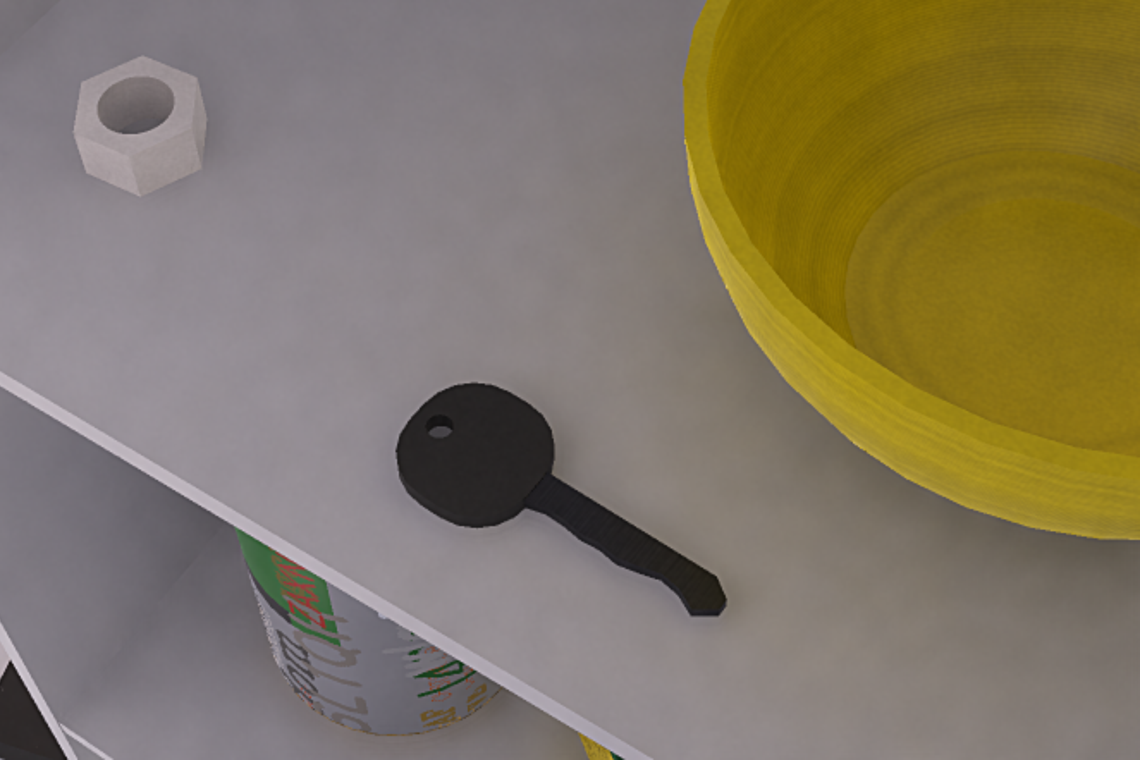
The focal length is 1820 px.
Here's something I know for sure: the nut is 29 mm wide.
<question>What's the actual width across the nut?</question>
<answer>29 mm</answer>
